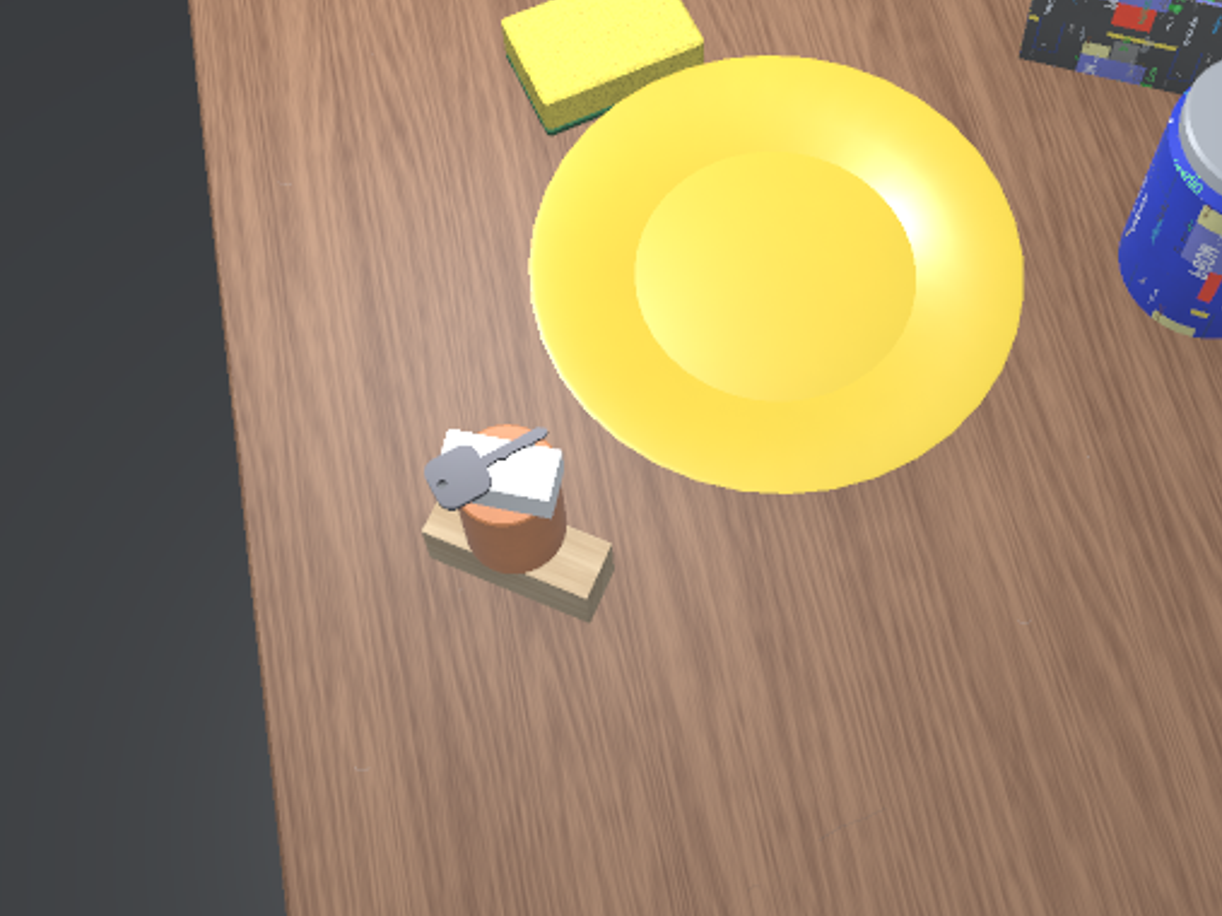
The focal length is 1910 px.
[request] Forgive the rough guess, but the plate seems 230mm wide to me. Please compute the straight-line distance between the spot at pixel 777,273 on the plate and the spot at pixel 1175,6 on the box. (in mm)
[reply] 253mm
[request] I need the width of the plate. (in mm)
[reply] 256mm
